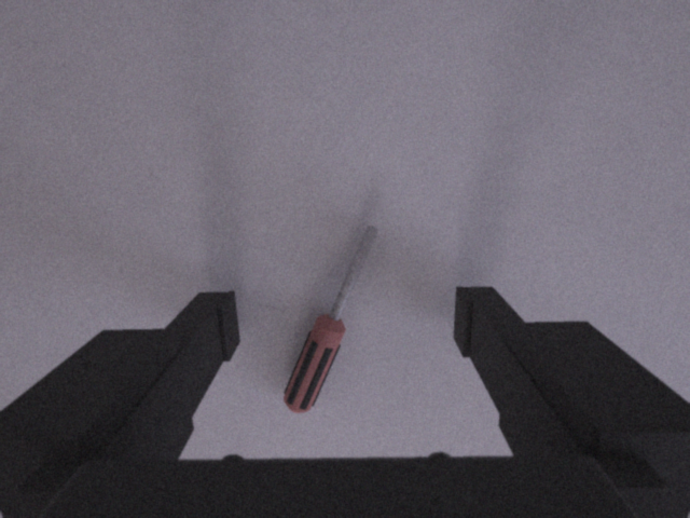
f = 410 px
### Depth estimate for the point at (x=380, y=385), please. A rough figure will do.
7in.

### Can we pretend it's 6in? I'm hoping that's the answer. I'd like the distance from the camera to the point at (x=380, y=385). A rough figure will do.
7in.

